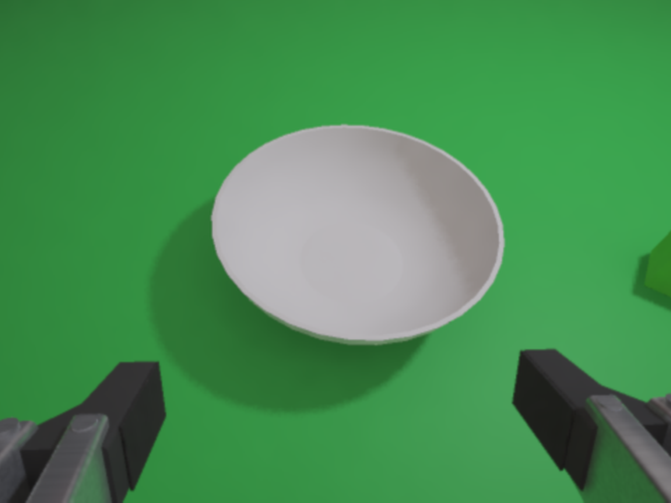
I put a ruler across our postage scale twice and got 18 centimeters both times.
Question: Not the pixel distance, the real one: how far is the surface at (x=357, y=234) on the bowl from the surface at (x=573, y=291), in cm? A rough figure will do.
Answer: 17 centimeters

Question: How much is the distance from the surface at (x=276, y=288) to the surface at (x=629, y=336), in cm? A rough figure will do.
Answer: 26 centimeters

